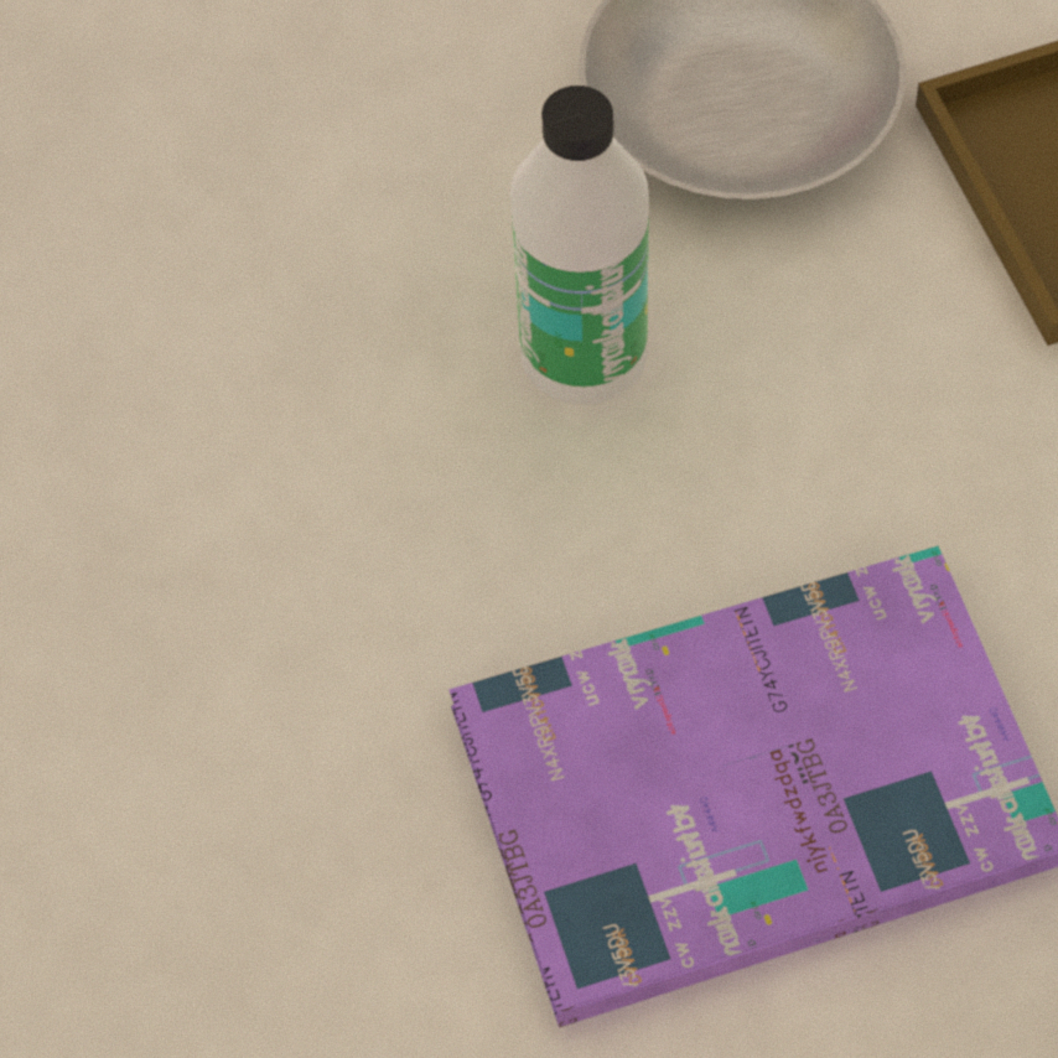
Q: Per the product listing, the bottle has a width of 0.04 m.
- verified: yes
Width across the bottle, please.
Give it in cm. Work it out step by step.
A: Actual size ≈ 4.0 cm (your figure)
There's nothing to calculate: the width is 4.0 cm.
